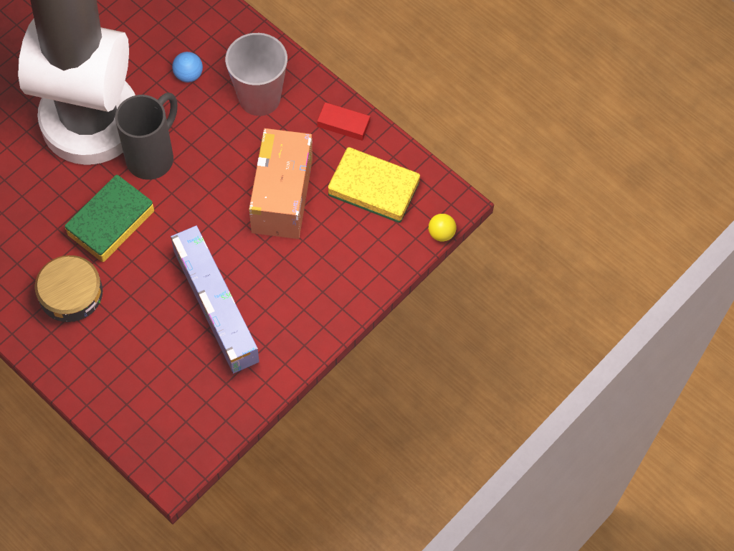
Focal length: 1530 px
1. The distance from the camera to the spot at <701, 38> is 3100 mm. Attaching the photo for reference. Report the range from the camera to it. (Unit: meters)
3.1 m
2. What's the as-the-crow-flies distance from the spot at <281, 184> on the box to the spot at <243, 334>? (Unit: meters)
approximately 0.22 m
